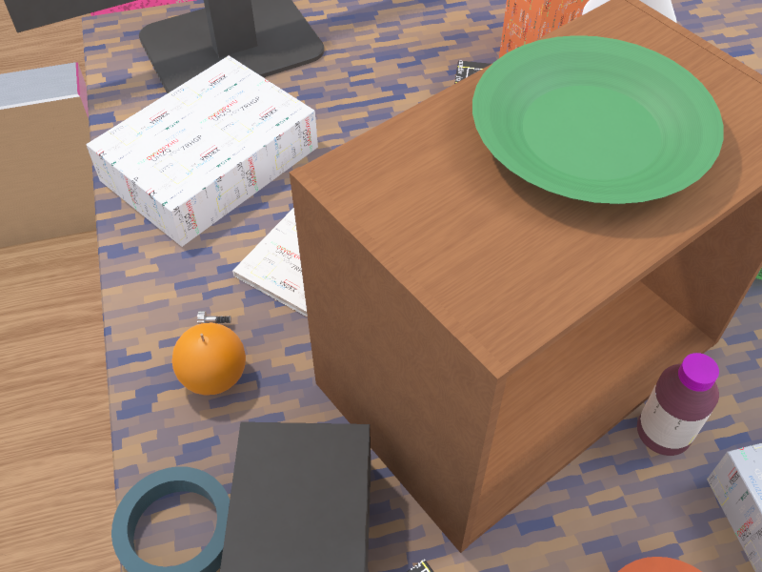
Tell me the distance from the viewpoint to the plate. approximately 61.5 cm
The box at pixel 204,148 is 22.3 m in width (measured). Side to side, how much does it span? That 22.3 m doesn't fit this picture. I'd estimate 22.3 cm.
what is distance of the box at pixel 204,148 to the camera approximately 93.6 cm
